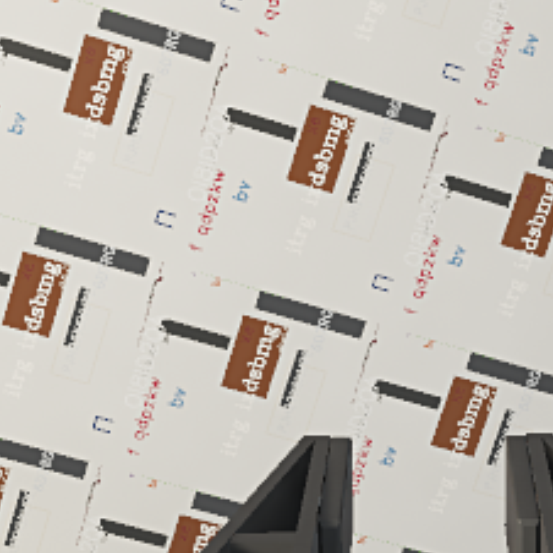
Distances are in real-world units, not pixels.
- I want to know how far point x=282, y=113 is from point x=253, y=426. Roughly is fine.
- 9 centimeters.
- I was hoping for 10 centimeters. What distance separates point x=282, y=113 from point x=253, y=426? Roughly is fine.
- 9 centimeters.
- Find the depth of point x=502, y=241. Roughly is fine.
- 36 centimeters.
